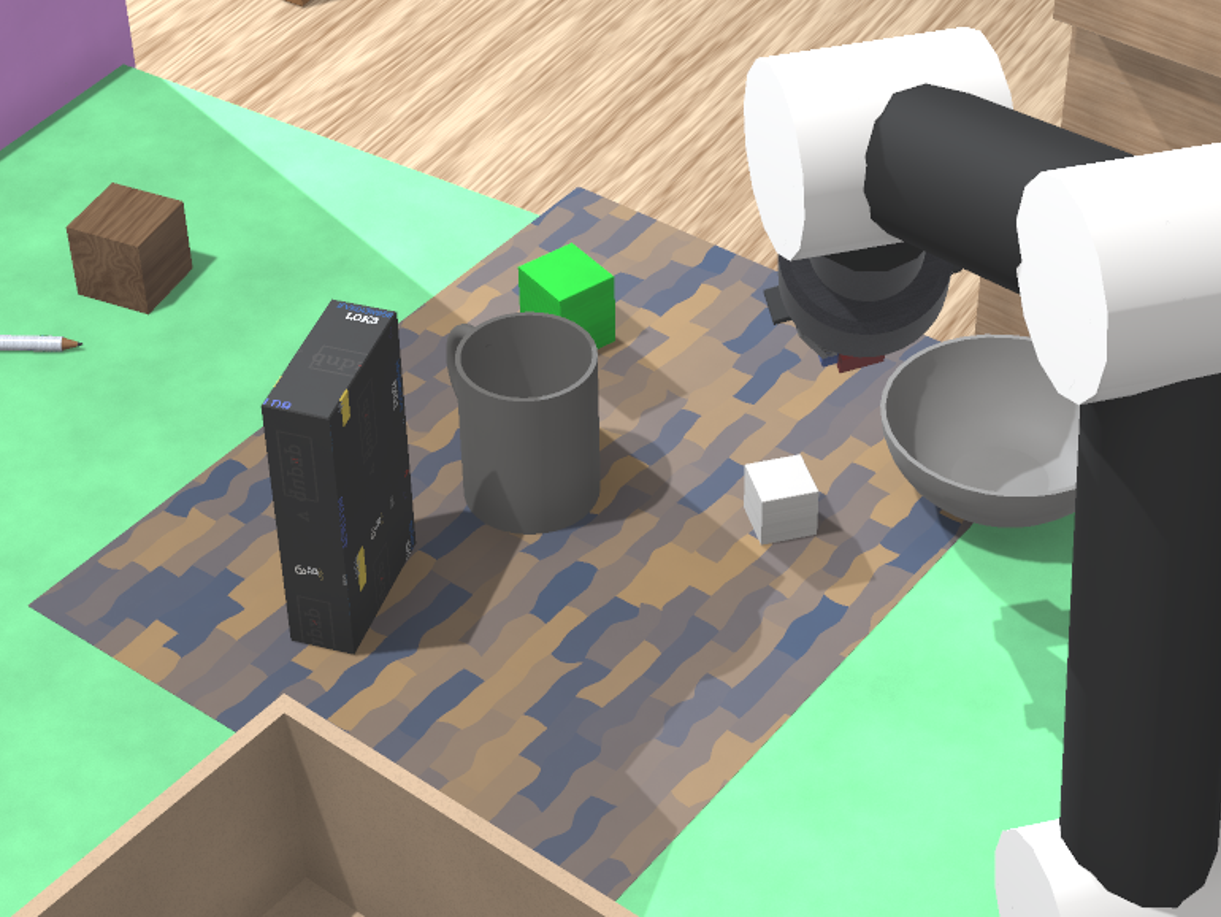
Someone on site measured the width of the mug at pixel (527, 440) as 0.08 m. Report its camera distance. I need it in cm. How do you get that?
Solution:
Actual size = 8.0 cm, as given
Opposite edges: (461, 425), (599, 421)
Size in pixels = √((599 - 461)² + (425 - 421)²) = 138 px
Focal length ≈ 2570 px
Distance from the camera = focal length × actual size / size in pixels = 2570 × 8.0 / 138 = 149.0 cm
